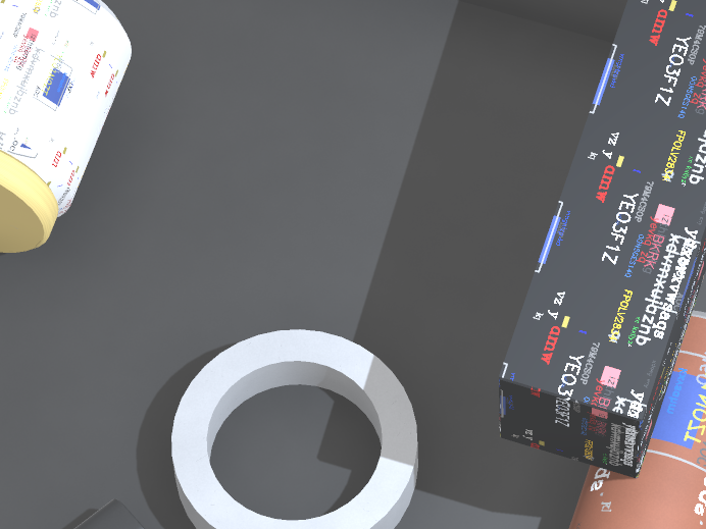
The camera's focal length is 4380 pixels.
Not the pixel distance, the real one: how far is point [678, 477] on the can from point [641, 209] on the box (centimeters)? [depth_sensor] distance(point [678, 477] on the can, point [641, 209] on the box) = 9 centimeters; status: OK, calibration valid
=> 9 centimeters
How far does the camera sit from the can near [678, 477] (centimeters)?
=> 140 centimeters
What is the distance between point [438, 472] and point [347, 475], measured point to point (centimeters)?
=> 3 centimeters
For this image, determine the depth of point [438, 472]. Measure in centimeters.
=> 146 centimeters
